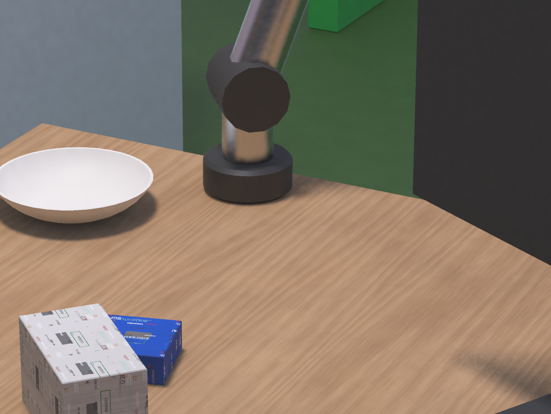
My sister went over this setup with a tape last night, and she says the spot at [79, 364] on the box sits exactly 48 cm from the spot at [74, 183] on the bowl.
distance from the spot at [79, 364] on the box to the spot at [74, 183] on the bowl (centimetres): 48
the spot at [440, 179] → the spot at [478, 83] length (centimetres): 10
